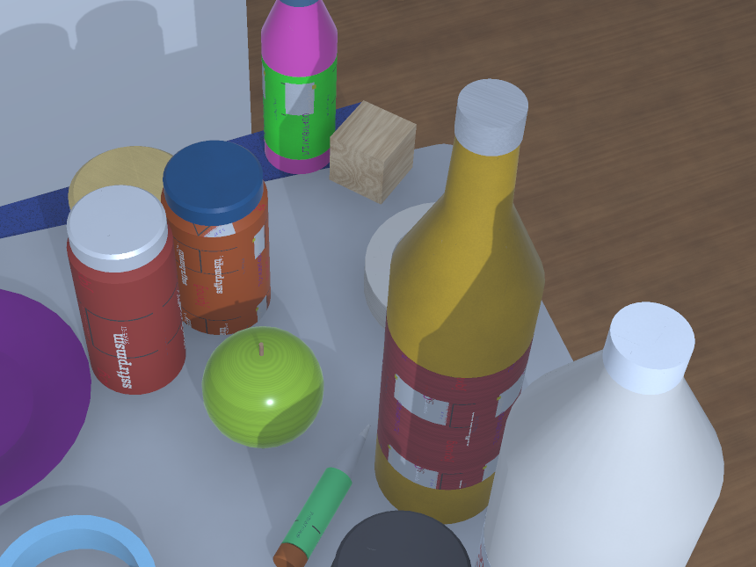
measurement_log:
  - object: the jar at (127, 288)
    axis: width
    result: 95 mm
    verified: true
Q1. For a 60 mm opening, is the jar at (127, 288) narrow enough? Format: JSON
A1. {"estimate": false}

